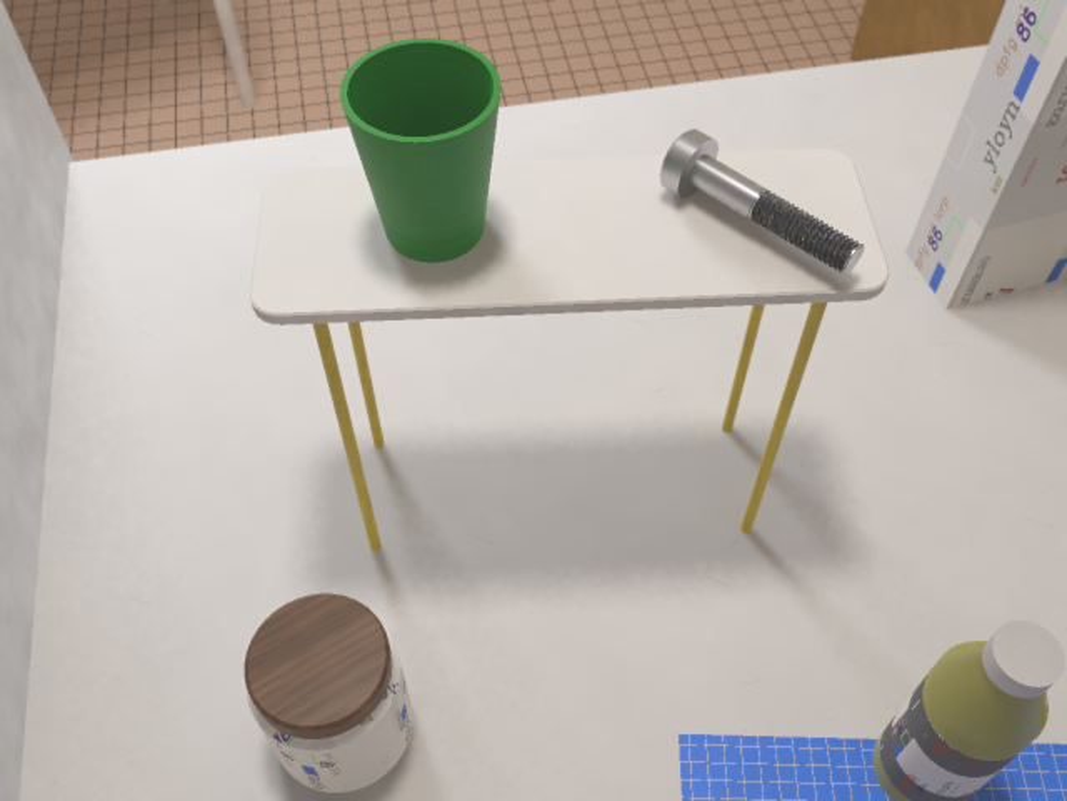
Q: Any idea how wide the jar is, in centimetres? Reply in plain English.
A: The true width of the jar is 7.4 centimetres.
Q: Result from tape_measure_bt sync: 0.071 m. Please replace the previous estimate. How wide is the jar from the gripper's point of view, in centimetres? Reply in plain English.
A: In reality, the jar is 7.1 centimetres wide.
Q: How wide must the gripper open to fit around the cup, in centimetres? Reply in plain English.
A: The width across the cup works out to 5.3 centimetres.
